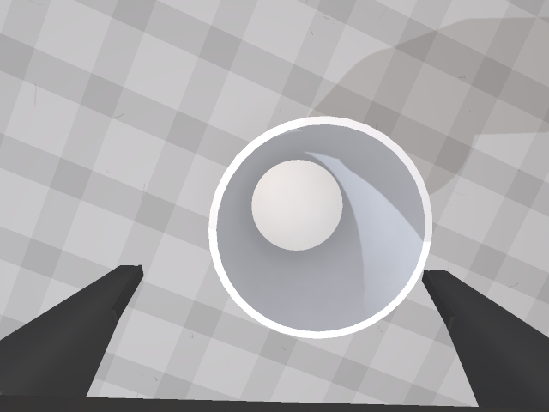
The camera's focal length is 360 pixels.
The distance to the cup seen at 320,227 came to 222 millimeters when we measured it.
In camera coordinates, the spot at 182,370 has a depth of 233 millimeters.
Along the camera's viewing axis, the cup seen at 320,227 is 222 millimeters out.
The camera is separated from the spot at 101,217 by 217 millimeters.
